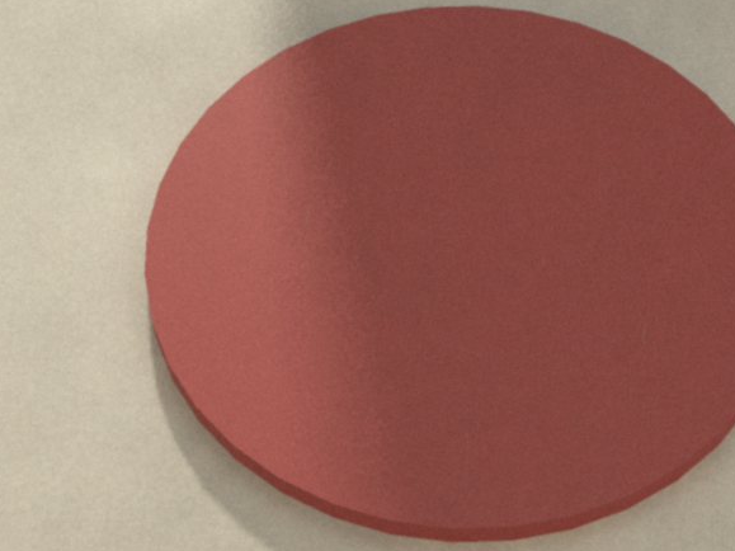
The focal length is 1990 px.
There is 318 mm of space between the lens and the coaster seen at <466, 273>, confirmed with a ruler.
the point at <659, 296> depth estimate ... 315 mm
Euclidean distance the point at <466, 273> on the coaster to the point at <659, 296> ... 31 mm
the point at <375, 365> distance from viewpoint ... 308 mm
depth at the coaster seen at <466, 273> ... 318 mm
